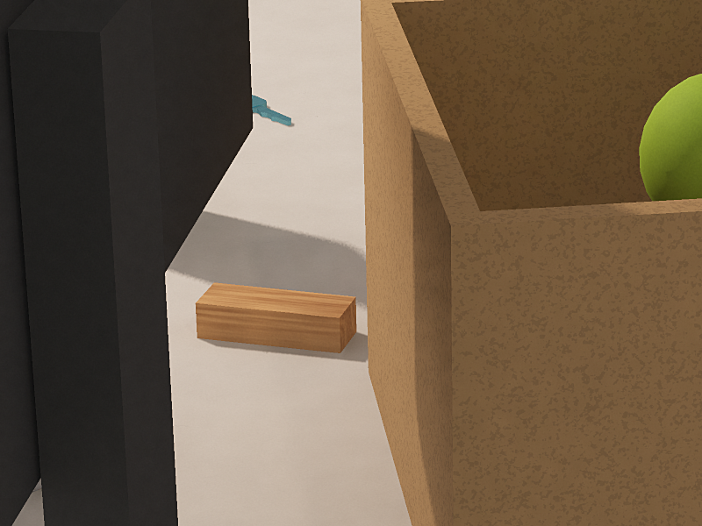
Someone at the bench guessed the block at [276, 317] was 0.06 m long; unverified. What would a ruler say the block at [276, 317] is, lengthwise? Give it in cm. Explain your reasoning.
Depth ~ 123.6 cm
Edge pixels: (196, 309), (356, 325)
Size in the image = sqrt((356 - 196)**2 + (325 - 309)**2) = 161 px
Focal length ~ 2780 px
True size = depth * size in the image / focal length = 123.6 * 161 / 2780 = 7.2 cm
